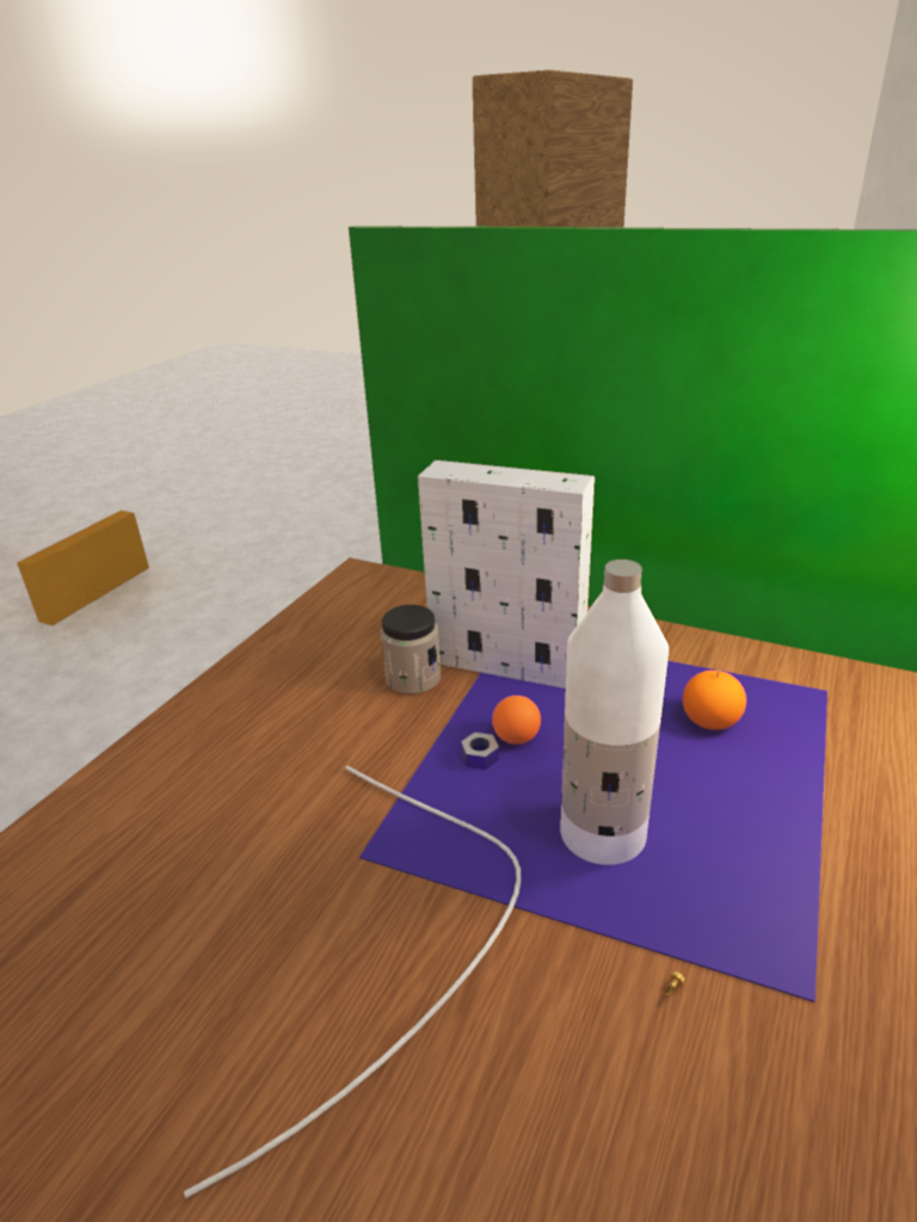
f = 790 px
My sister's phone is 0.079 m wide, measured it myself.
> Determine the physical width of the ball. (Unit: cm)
The span of the ball from edge to edge is 5.5 centimetres.
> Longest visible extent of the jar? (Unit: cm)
The overall length of the jar works out to 11.5 centimetres.
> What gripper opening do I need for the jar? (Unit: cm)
Width-wise, the jar comes in at 7.2 centimetres.
